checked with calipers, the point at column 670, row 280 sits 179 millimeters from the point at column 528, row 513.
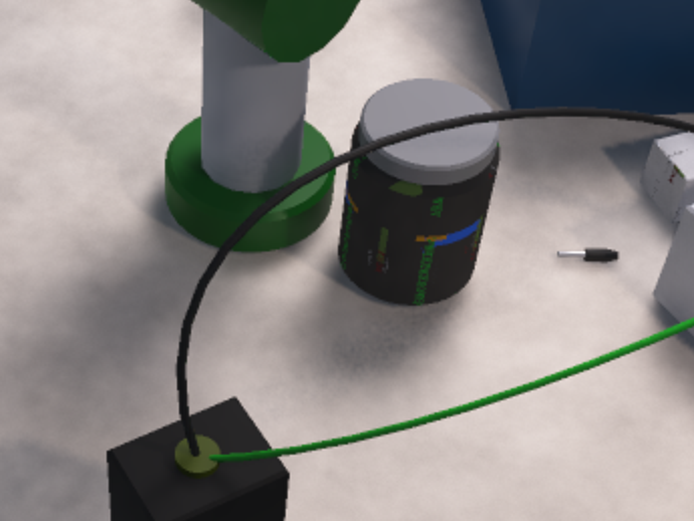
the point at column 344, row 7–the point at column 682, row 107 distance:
307 millimeters
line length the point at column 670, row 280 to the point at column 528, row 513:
179 millimeters
